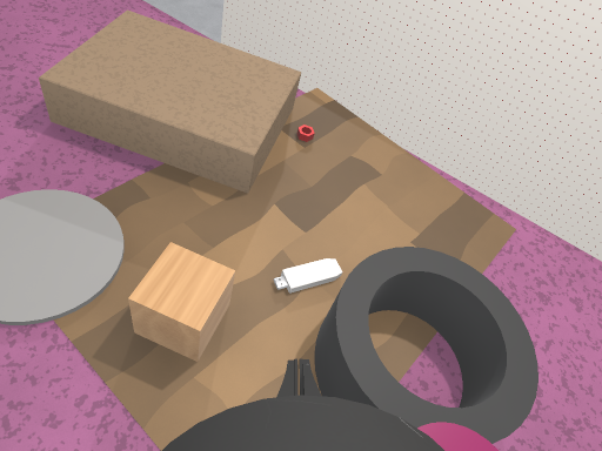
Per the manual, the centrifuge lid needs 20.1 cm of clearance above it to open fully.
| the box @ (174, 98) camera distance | 32.1 cm |
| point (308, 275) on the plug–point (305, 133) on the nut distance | 14.9 cm |
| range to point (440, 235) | 34.6 cm |
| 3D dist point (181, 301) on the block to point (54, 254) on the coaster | 9.7 cm |
